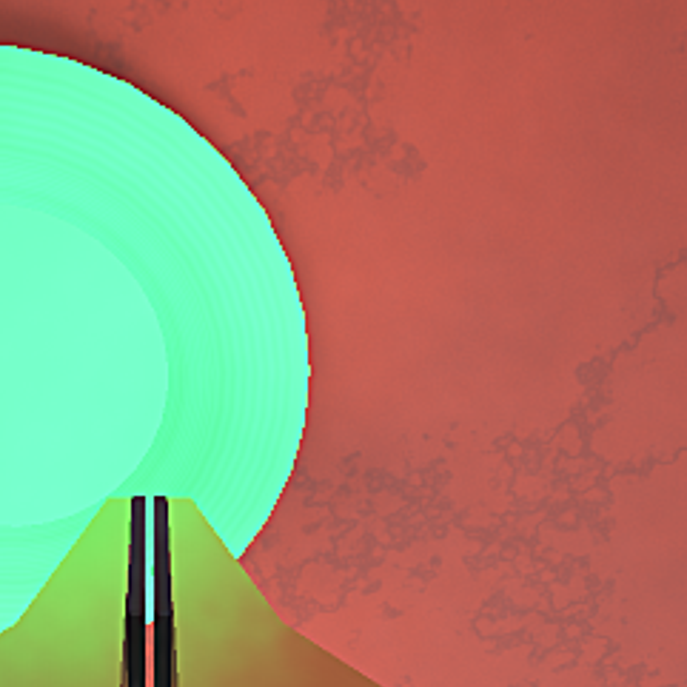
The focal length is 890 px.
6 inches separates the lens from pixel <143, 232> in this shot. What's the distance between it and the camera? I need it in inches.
6 inches

